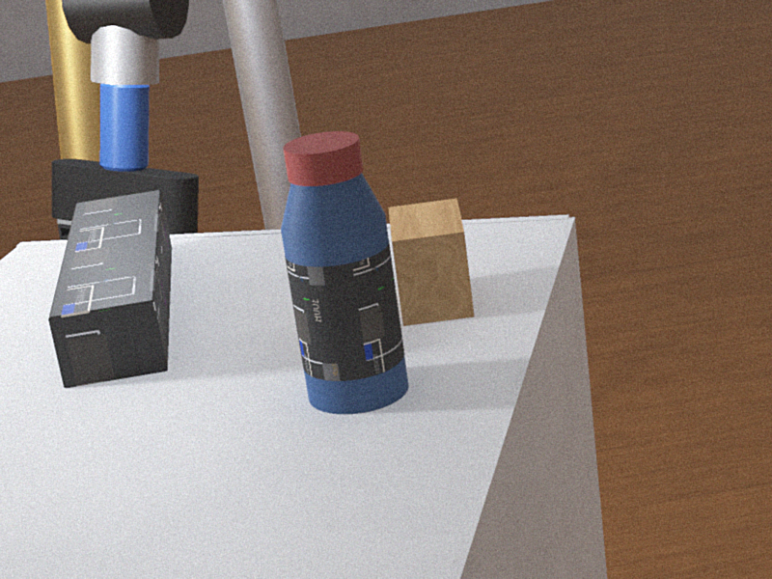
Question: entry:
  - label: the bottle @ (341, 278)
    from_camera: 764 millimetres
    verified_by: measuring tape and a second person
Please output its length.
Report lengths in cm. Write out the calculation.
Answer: Depth = 76.4 cm (as stated)
Endpoints: (320, 133), (360, 412)
Span in the image = √((360 - 320)² + (412 - 133)²) = 282 px
Focal length ≈ 1510 px
Actual span = depth · span in the image / focal length = 76.4 · 282 / 1510 = 14.3 cm
